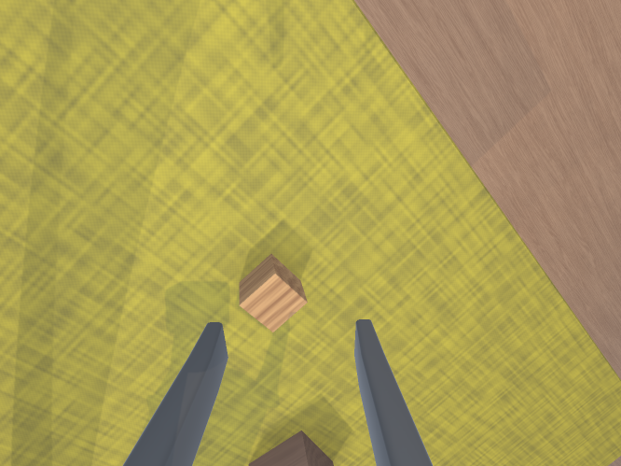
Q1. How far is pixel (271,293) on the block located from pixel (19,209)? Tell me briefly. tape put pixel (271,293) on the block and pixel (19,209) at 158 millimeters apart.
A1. The straight-line distance between pixel (271,293) on the block and pixel (19,209) is 158 millimeters.

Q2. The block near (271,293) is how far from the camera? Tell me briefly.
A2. The distance between the lens and the block near (271,293) is 225 millimeters.

